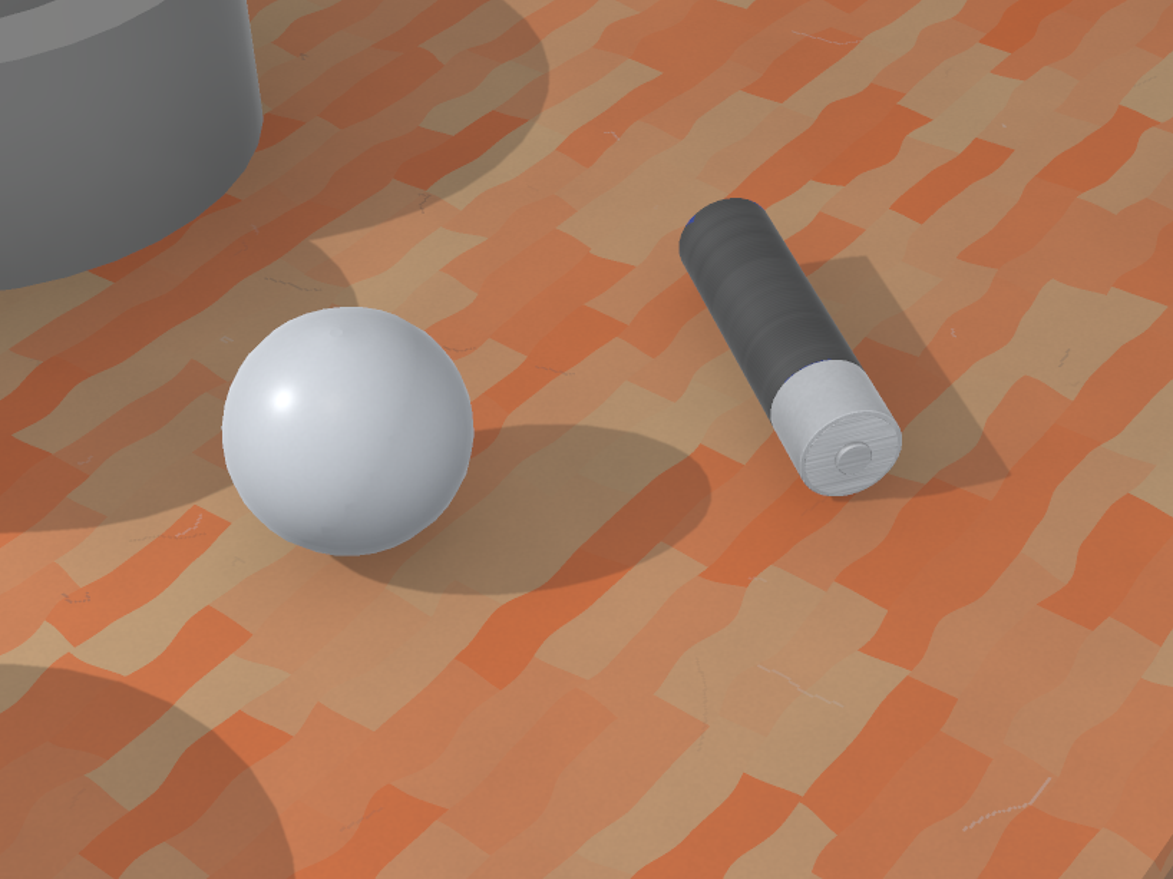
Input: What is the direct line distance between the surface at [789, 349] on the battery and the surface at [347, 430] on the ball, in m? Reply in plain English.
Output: I get 0.08 m.
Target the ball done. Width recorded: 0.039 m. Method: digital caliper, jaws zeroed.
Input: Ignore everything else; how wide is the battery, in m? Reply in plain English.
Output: 0.018 m wide.
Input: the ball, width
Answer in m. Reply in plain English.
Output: The stated value is 0.039 m.
